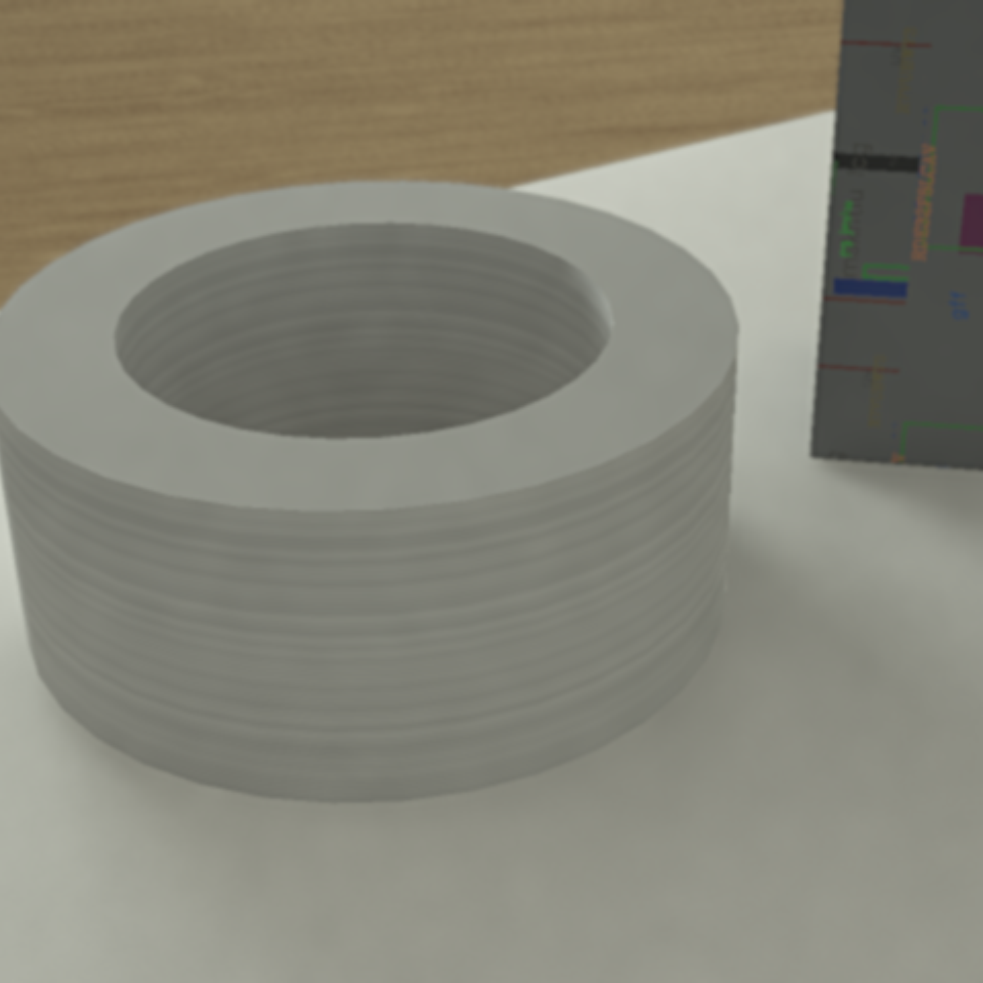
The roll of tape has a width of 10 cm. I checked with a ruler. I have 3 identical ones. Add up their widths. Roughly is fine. 30 cm
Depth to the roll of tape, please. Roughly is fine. ~24 cm
